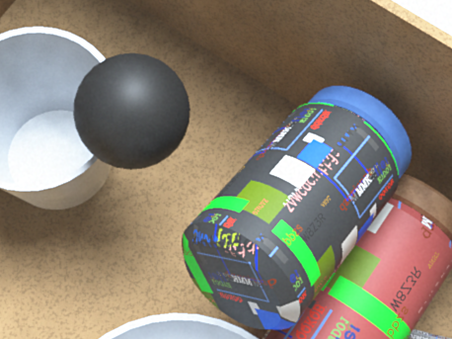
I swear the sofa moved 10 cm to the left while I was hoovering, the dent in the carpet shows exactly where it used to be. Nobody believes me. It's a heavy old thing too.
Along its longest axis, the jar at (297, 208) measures 12.8 cm.
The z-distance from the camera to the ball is 47.1 cm.
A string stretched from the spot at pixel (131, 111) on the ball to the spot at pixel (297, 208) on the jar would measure 8.9 cm.
